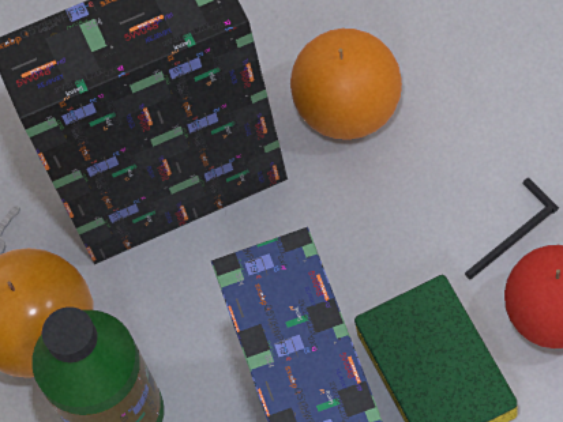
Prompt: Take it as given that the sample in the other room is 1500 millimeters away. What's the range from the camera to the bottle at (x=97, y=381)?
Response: About 1084 millimeters

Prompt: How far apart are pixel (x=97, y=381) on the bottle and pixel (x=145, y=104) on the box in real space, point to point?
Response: About 168 millimeters

